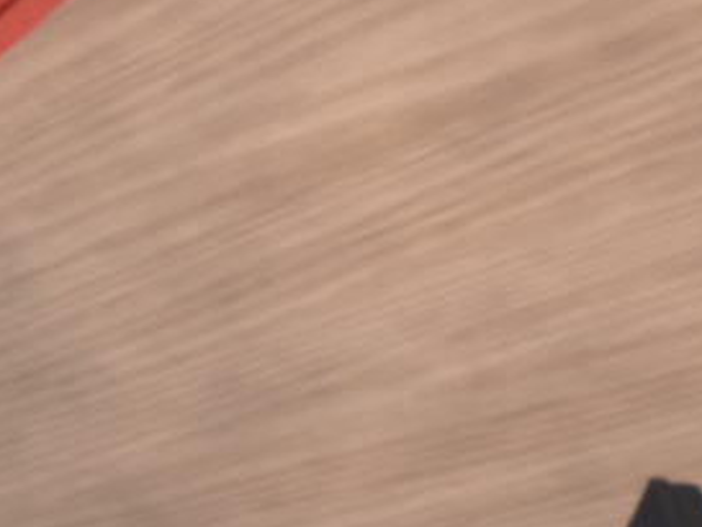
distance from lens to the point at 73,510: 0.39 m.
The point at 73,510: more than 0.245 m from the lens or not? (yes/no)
Yes

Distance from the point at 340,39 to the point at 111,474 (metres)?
0.197 m

